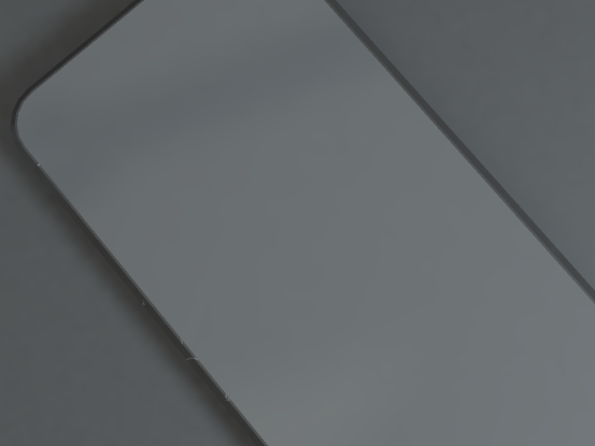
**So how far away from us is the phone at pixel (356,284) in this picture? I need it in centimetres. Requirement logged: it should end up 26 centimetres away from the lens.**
20.5

